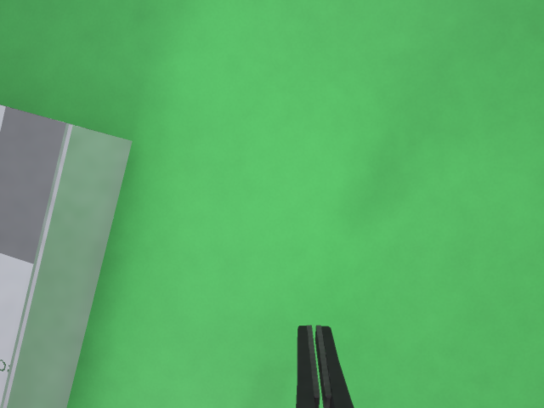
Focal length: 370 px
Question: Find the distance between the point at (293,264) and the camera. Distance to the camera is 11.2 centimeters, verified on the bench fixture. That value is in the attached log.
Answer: Along the camera's viewing axis, the point at (293,264) is 11.2 centimeters out.

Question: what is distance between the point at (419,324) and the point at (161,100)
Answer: In the real scene, the point at (419,324) and the point at (161,100) are separated by 10.4 centimeters, point to point.

